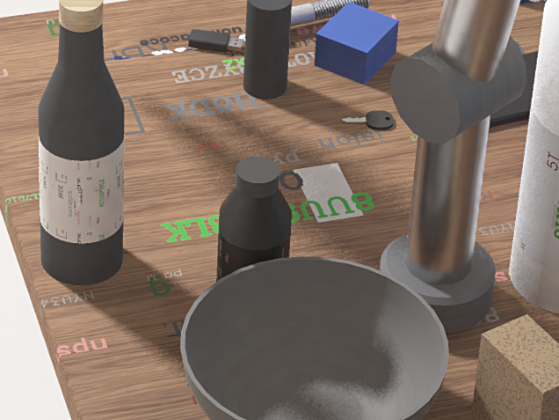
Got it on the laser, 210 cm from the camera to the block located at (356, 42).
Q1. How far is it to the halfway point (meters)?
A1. 1.05

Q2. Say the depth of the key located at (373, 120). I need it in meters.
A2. 2.07

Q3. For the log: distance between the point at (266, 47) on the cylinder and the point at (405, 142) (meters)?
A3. 0.13

